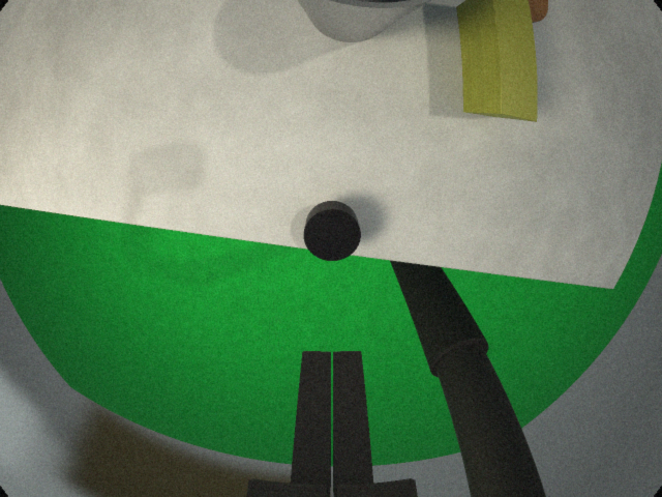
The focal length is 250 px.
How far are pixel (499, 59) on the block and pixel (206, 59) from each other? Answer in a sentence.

Taking depth into account, pixel (499, 59) on the block and pixel (206, 59) are 21.3 centimeters apart.

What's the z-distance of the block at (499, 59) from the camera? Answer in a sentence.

Seen from the camera, the block at (499, 59) lies at a depth of 10.4 centimeters.

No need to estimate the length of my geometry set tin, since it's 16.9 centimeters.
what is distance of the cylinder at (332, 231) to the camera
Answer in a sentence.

Relative to the camera, the cylinder at (332, 231) sits at a depth of 19.7 centimeters.

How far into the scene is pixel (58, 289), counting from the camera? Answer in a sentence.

The camera is separated from pixel (58, 289) by 125.1 centimeters.

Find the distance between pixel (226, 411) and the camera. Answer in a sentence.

Pixel (226, 411) has a depth from the camera of 192.4 centimeters.

